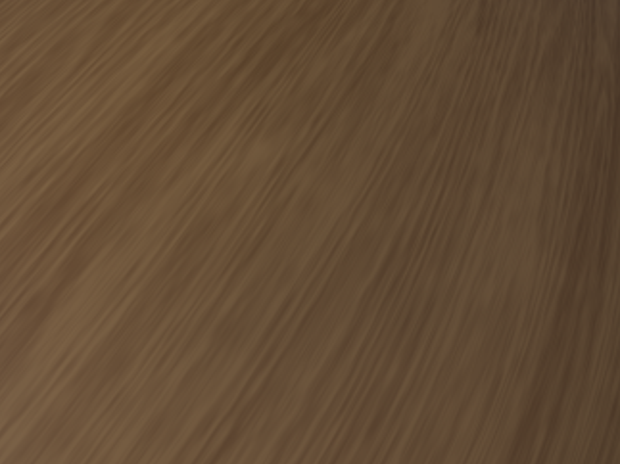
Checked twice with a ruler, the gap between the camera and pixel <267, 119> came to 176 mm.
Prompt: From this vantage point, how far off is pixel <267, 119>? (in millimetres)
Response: The camera is 176 mm from pixel <267, 119>.

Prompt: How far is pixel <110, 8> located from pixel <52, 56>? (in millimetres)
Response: 30 mm

